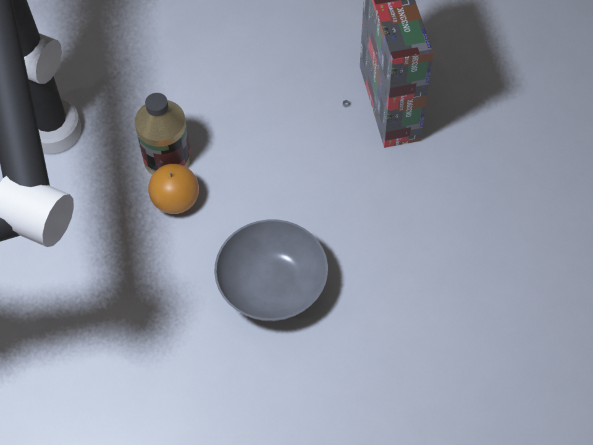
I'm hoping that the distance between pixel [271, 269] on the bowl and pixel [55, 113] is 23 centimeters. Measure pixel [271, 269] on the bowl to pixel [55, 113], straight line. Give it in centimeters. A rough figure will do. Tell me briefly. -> About 38 centimeters.
